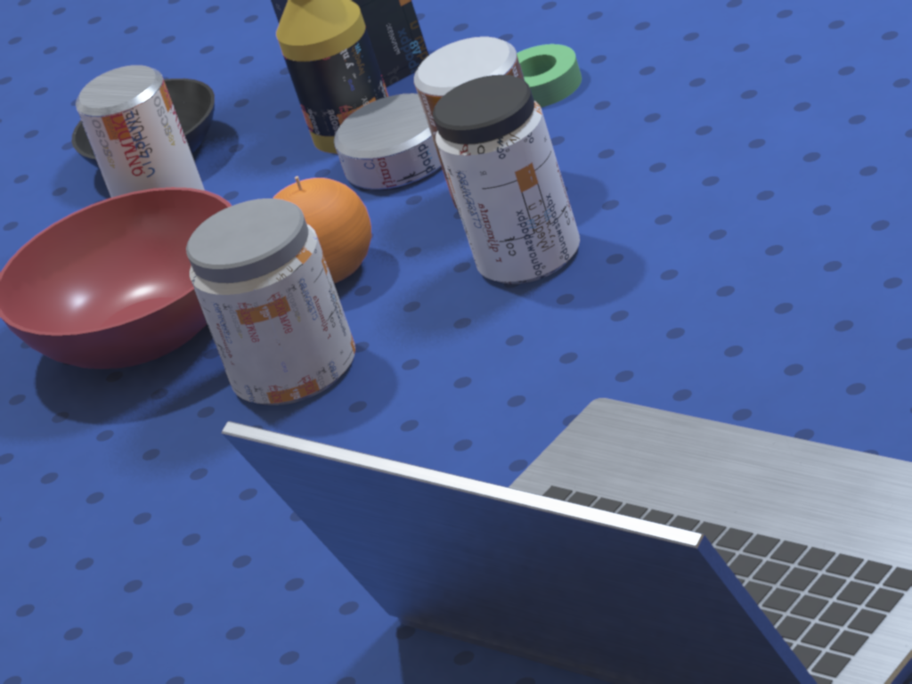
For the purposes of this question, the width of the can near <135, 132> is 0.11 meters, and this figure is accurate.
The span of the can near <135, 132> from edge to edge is 0.11 meters.
